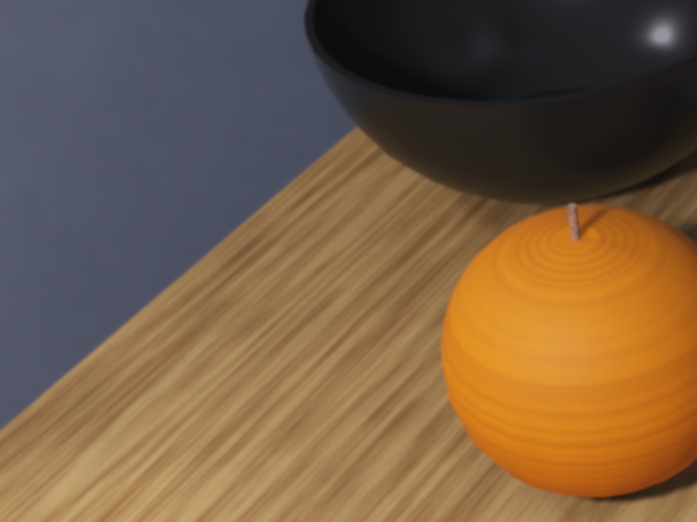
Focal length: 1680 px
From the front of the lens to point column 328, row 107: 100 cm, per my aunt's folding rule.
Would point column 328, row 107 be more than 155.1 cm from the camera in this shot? No
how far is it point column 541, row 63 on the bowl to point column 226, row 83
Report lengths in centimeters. 40.9 cm
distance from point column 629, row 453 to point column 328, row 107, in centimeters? 66.6 cm
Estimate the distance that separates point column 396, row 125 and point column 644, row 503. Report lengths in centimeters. 12.5 cm
